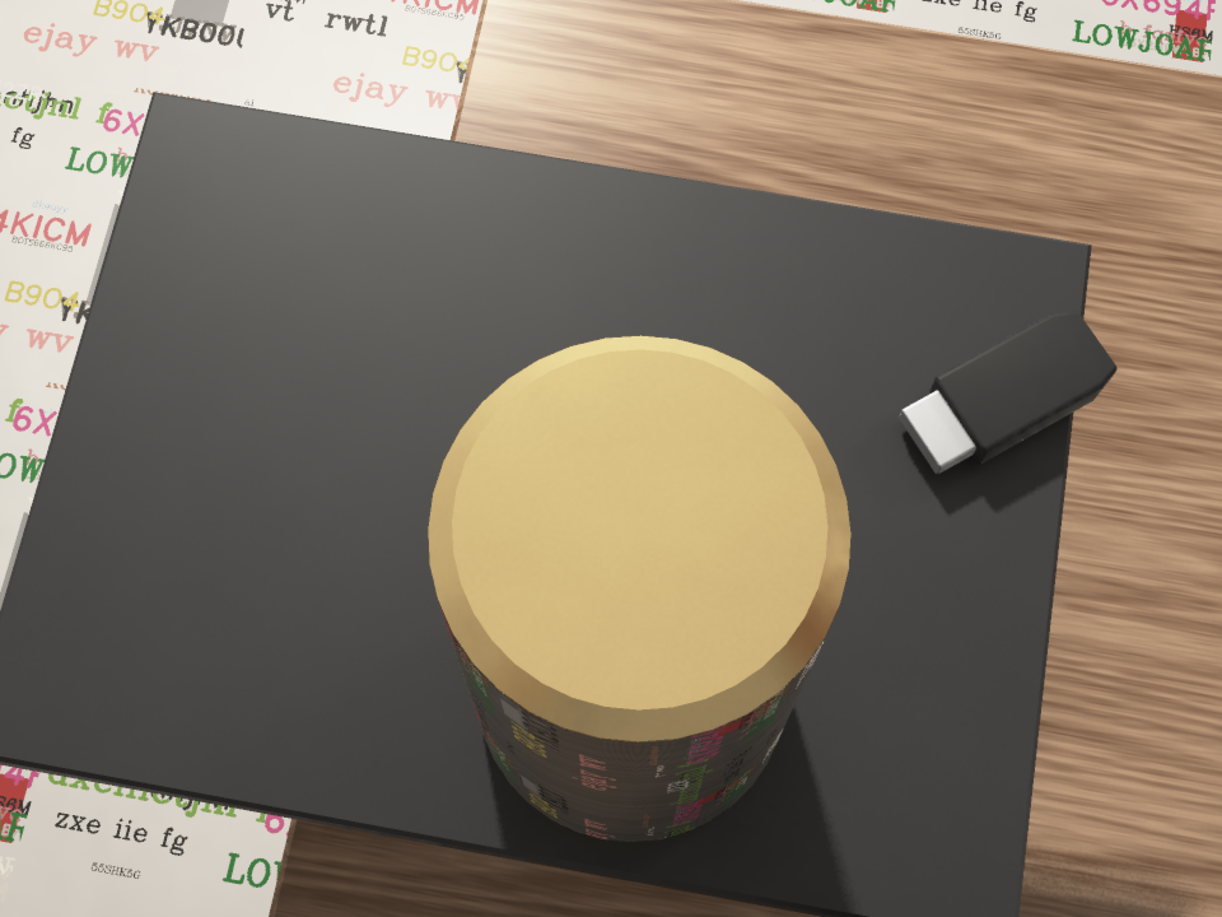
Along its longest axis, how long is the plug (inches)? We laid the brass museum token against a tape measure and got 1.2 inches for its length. roughly 1.9 inches
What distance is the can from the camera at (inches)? roughly 11.3 inches
